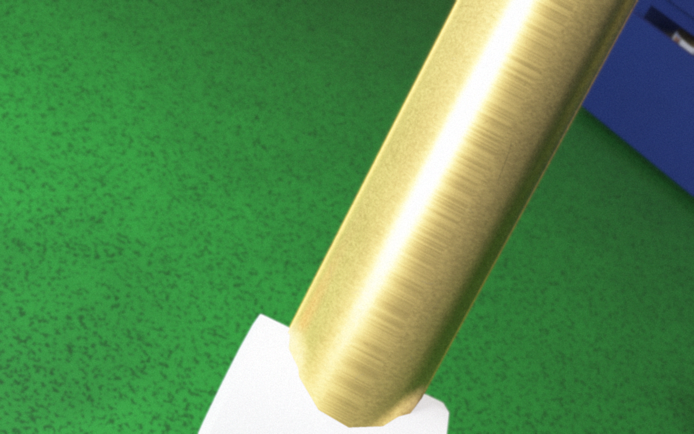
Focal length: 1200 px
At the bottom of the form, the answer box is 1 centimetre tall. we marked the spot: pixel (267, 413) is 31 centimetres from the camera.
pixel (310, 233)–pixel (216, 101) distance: 16 centimetres
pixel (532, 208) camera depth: 100 centimetres
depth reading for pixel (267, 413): 31 centimetres
